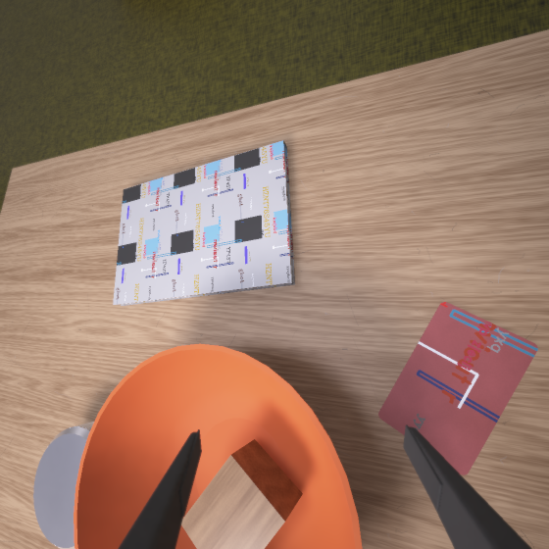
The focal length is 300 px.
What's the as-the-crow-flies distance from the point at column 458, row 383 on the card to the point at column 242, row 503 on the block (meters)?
0.146 meters.

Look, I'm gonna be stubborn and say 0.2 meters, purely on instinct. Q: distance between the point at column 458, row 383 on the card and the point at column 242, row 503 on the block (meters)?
0.146 meters.

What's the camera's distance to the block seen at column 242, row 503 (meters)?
0.175 meters.

